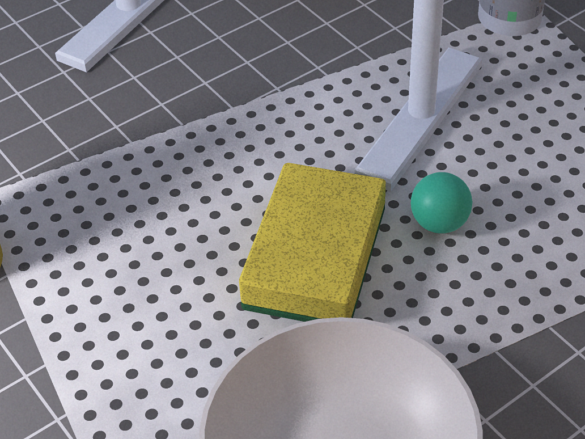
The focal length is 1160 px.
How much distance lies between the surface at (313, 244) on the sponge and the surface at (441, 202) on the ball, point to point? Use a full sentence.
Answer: Going straight from the surface at (313, 244) on the sponge to the surface at (441, 202) on the ball covers 9.2 cm.
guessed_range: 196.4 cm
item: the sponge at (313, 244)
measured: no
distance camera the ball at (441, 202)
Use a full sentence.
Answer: The camera is separated from the ball at (441, 202) by 78.4 cm.
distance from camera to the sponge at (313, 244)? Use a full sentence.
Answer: The distance from the camera to the sponge at (313, 244) is 76.7 cm.
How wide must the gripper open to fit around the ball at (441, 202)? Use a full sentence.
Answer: The ball at (441, 202) has a width of 4.2 cm.
